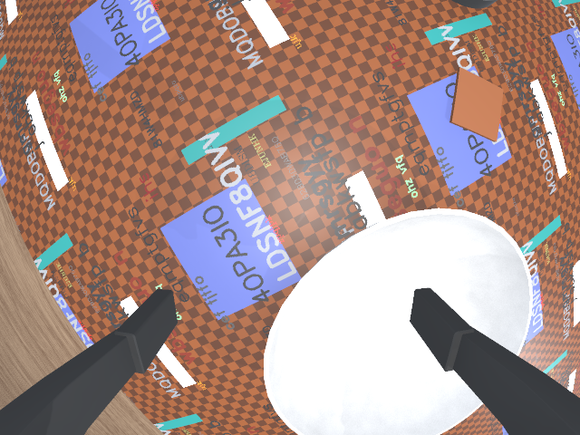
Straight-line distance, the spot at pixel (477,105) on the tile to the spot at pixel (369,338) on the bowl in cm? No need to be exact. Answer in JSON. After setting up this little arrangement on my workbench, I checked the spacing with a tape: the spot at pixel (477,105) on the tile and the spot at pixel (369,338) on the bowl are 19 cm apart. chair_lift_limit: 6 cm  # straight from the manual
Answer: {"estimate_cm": 19}
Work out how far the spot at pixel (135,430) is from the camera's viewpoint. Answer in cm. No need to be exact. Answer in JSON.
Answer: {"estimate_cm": 113}
